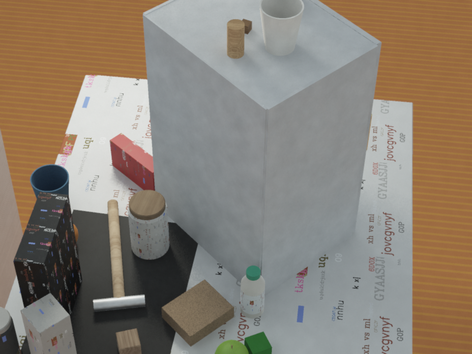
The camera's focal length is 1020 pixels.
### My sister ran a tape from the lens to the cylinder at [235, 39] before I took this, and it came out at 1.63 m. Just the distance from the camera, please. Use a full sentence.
The distance between the lens and the cylinder at [235, 39] is 1.63 m.

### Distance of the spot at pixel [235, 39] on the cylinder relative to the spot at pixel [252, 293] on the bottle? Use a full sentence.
In the real scene, the spot at pixel [252, 293] on the bottle and the spot at pixel [235, 39] on the cylinder are separated by 0.48 m, point to point.

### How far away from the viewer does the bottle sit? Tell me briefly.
Measured from the camera, the bottle is 1.83 m away.

